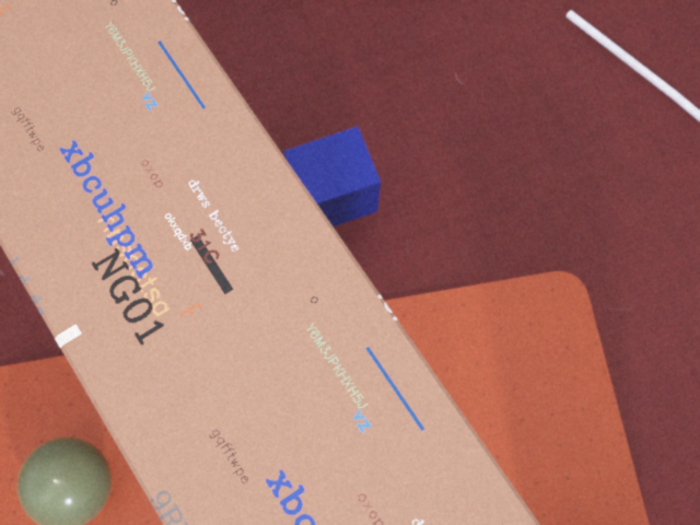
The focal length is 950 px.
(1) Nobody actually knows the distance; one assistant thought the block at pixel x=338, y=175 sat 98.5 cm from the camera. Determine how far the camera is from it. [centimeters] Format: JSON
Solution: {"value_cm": 44.4}
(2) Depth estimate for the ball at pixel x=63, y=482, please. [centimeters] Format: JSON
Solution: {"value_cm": 39.8}
